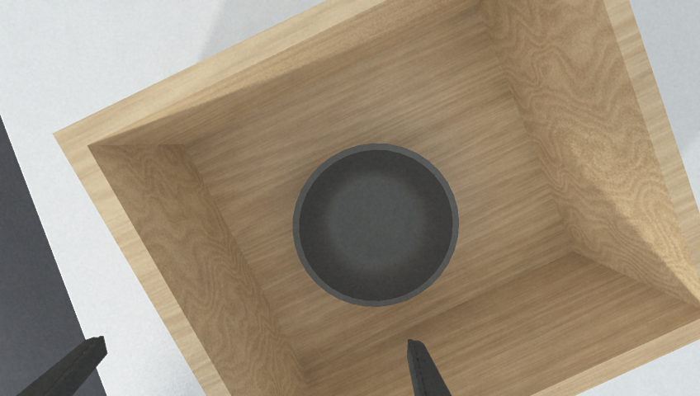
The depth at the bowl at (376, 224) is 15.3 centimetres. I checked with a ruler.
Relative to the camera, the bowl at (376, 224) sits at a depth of 15.3 centimetres.
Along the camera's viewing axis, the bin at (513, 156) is 15.5 centimetres out.
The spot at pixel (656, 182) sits 10 centimetres from the camera.
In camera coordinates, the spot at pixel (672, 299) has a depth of 11.3 centimetres.
